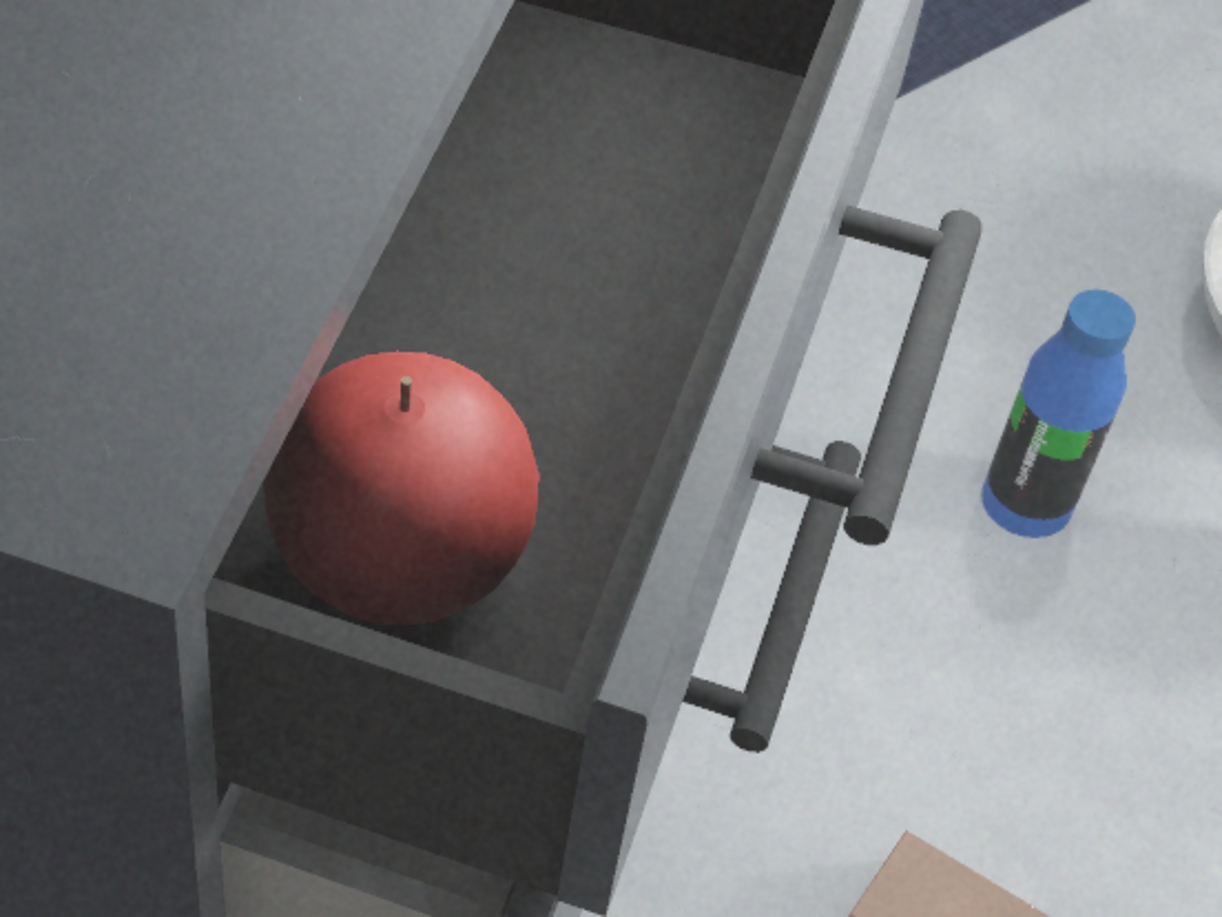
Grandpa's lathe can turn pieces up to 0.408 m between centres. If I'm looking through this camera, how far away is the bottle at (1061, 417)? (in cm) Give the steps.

True size ≈ 4.4 cm
Edges: (1016, 394), (1107, 430)
Apparent size = √((1107 - 1016)² + (430 - 394)²) = 98 px
Focal length ≈ 2320 px
Distance from the camera = focal length · true size / apparent size = 2320 · 4.4 / 98 = 104.2 cm
